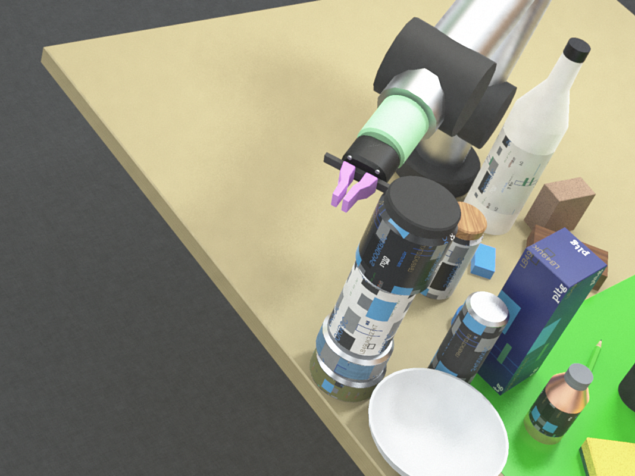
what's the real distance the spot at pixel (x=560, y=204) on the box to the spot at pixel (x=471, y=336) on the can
0.4m

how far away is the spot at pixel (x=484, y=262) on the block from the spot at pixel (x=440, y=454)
0.3m

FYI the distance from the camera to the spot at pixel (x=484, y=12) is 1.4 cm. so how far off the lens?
That 1.4 cm doesn't fit this picture. I'd estimate 1.4m.

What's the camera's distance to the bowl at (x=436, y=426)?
1.4m

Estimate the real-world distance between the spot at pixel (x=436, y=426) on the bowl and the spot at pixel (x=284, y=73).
0.6m

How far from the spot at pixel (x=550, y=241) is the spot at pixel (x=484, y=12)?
0.3m

